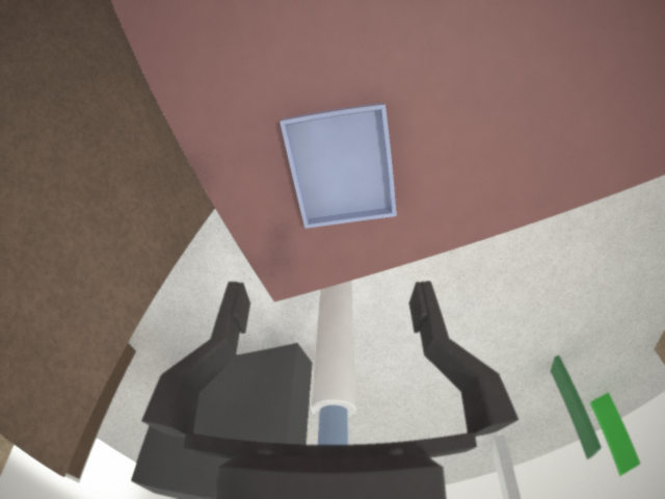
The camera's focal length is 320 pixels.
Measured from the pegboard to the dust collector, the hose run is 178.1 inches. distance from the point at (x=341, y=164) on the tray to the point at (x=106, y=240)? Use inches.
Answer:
Looks like 20.7 inches.
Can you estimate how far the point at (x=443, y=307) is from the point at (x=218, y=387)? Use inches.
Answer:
Looks like 44.5 inches.
